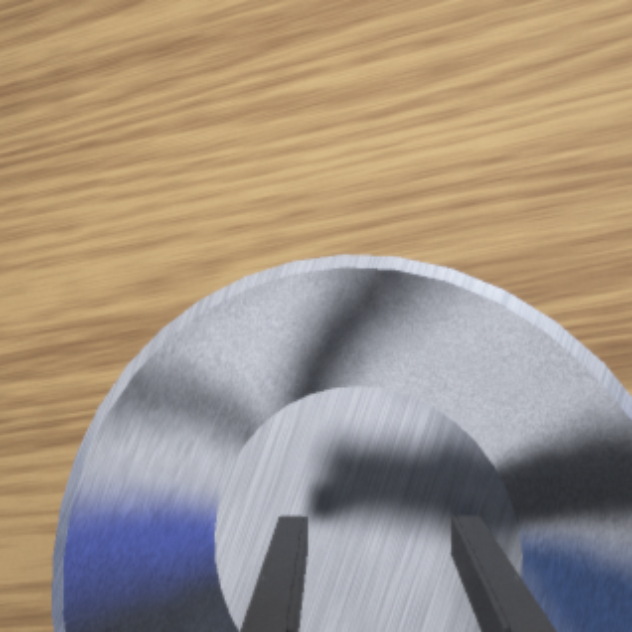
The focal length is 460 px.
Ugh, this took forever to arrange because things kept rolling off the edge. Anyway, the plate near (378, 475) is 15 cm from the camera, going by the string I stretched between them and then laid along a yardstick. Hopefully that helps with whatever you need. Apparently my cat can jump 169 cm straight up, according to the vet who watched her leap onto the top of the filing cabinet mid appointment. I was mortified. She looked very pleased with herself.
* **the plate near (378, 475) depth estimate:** 15 cm.
